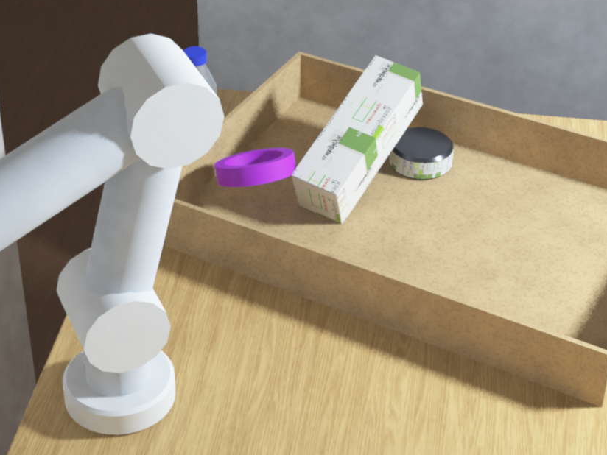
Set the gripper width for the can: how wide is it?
0.08 meters

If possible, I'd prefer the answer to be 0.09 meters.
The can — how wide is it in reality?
0.08 meters

